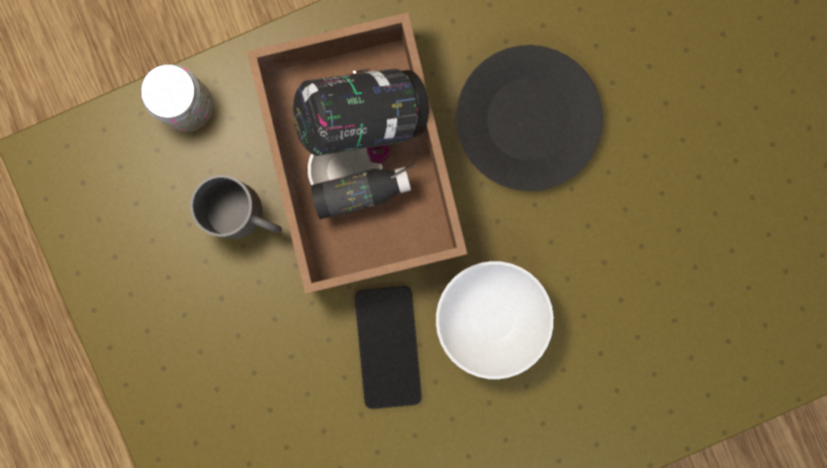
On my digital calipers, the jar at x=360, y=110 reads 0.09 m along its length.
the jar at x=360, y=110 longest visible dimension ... 0.09 m
